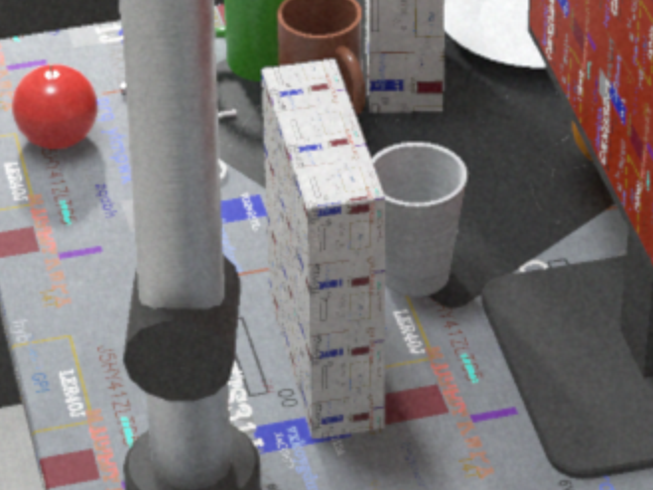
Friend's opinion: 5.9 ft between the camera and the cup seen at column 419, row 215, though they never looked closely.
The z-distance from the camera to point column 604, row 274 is 6.5 ft.
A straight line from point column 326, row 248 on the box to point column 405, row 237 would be 0.6 ft long.
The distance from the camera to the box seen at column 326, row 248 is 5.7 ft.
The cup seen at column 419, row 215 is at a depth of 6.2 ft.
